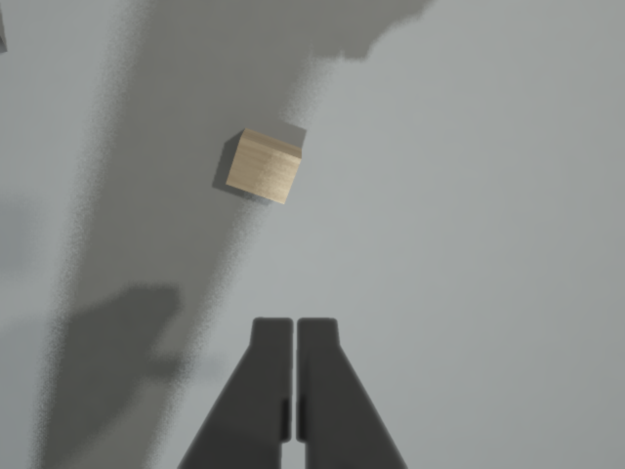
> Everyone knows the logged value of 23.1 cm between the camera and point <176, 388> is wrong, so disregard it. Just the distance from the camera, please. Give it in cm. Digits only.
27.6
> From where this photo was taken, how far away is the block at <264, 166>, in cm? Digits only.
20.1
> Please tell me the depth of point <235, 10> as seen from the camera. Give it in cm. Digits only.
19.1
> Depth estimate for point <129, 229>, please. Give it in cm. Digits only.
23.2
